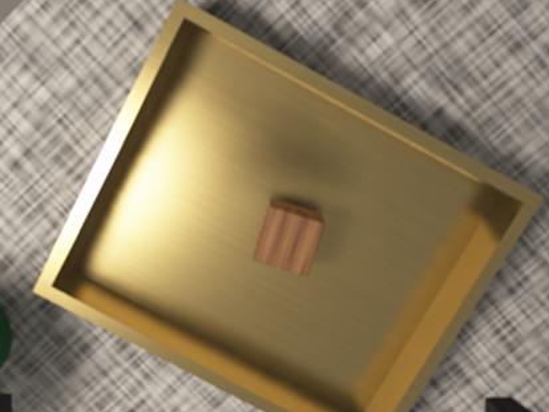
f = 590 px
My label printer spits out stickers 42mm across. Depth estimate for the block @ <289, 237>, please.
around 303mm
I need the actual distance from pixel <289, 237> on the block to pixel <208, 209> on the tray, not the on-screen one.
around 55mm
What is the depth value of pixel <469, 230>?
around 332mm
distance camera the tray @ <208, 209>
around 331mm
